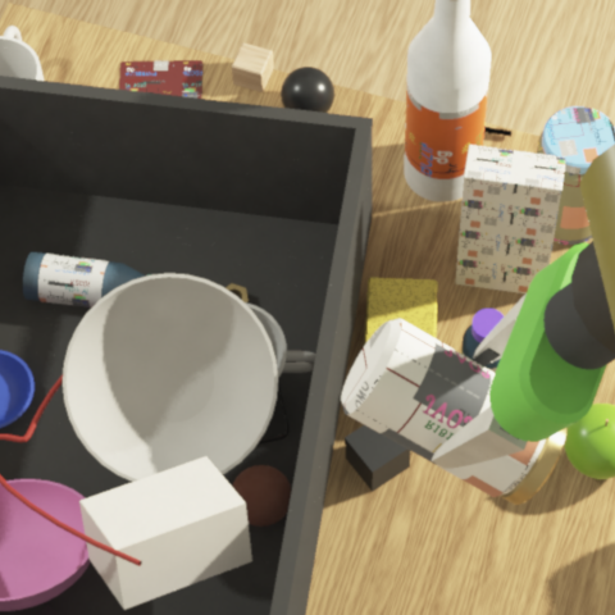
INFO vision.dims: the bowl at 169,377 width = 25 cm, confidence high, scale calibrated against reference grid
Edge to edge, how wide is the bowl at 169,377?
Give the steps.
Physical span = 25.0 cm, as given
There's nothing to calculate: the width is 25.0 cm.
